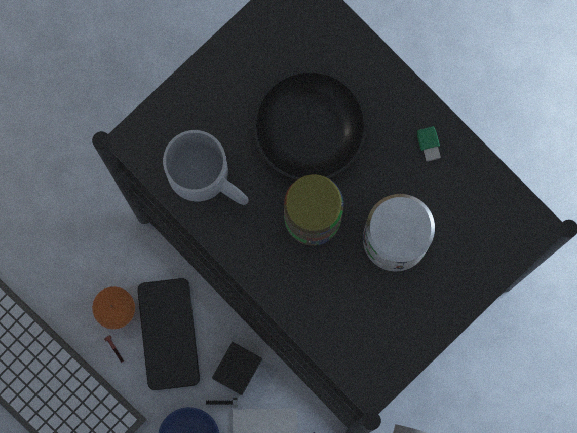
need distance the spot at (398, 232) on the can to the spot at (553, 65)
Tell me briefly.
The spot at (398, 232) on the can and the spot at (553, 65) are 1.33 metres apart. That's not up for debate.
I get 1.33 metres.
